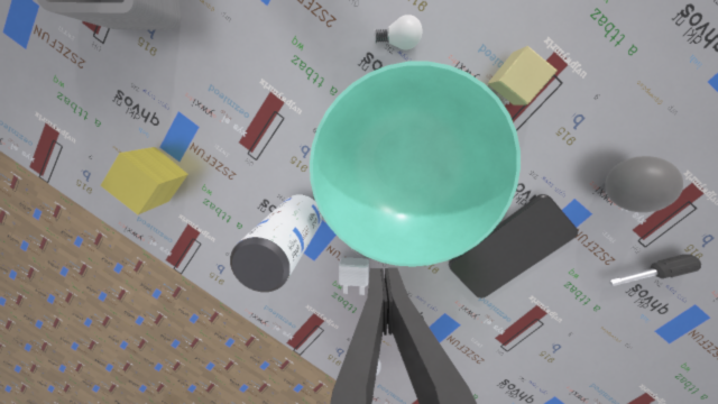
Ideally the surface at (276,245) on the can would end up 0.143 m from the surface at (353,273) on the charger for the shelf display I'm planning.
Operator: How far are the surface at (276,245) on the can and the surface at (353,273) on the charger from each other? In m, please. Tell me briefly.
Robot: About 0.15 m.
